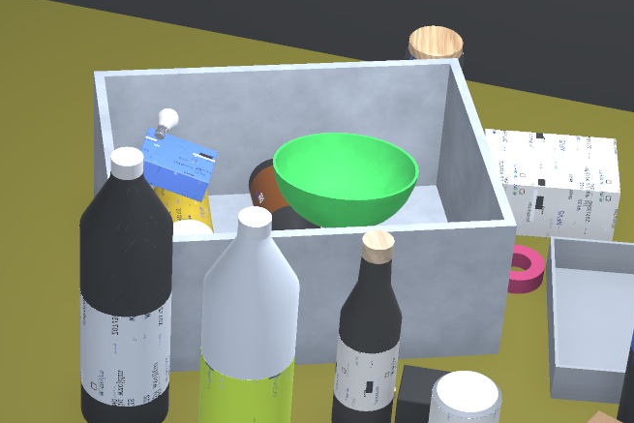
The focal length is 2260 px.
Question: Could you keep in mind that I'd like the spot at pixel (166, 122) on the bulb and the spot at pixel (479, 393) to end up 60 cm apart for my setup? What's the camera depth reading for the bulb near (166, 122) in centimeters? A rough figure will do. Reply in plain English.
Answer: Around 242 cm.

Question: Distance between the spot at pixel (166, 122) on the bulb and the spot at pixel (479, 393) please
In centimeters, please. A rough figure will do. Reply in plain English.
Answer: approx 51 cm

